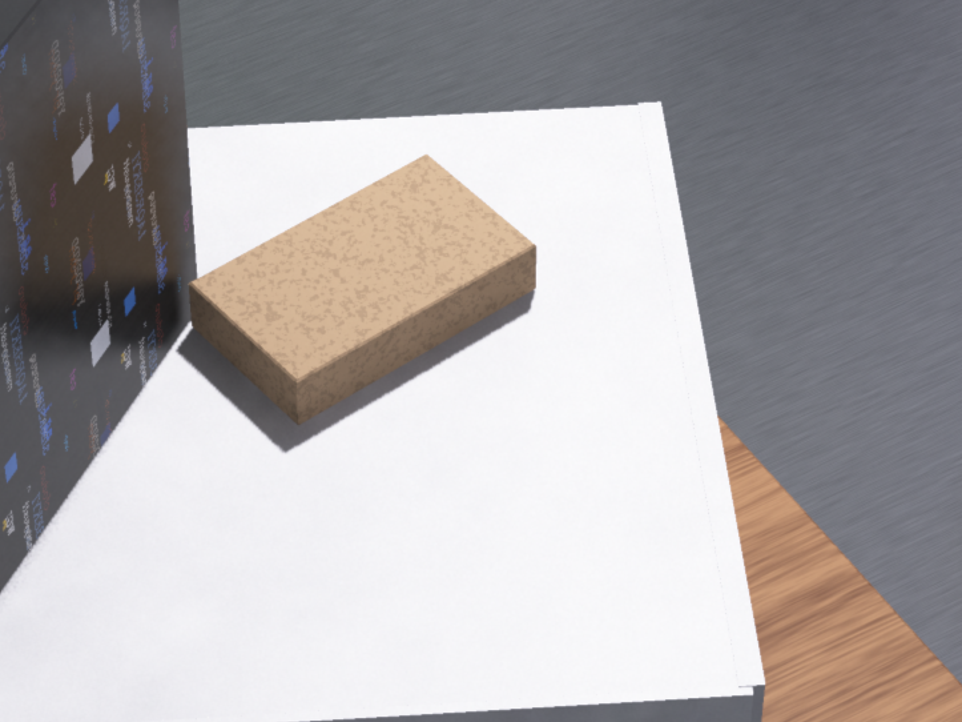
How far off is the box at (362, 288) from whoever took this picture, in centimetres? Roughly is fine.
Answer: 129 centimetres, roughly.
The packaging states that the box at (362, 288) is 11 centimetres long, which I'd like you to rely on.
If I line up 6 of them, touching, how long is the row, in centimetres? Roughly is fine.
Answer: It works out to 66 centimetres.
